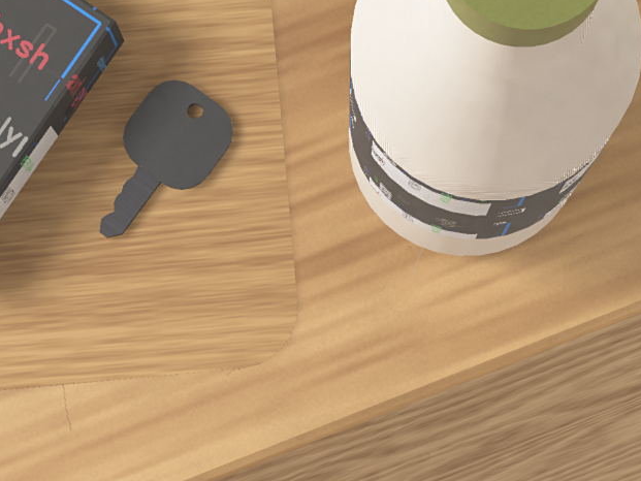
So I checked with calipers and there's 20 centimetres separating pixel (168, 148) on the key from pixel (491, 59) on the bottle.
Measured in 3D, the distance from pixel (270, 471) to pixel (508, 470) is 13 centimetres.
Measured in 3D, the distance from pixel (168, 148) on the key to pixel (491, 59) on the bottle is 20 centimetres.
